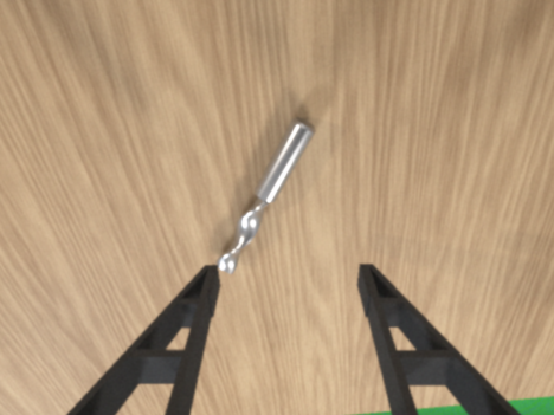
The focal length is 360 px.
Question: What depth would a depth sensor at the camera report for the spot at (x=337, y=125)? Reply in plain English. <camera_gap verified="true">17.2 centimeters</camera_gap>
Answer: Using the given value, 17.2 centimeters.

